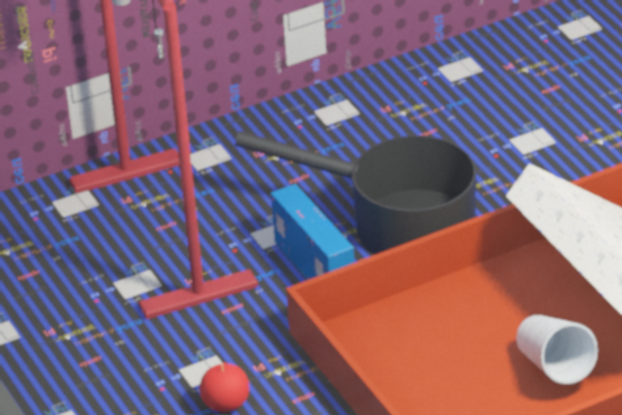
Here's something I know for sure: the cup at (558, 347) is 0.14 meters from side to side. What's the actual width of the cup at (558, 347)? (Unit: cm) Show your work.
Actual size ≈ 14.0 cm (given)
There's nothing to calculate: the width is 14.0 cm.
